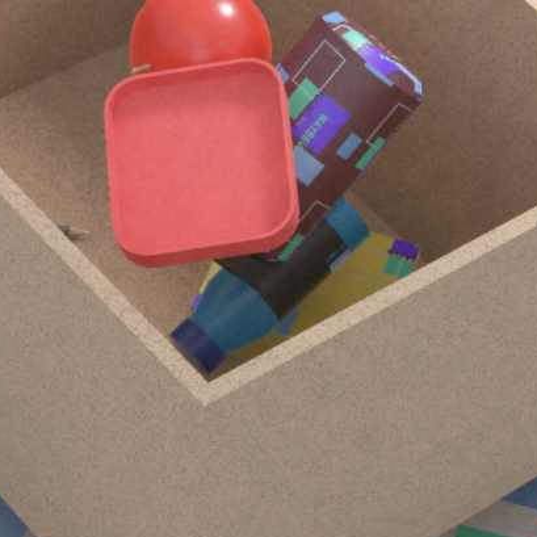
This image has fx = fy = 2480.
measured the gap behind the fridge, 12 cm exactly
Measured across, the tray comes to 9 cm.
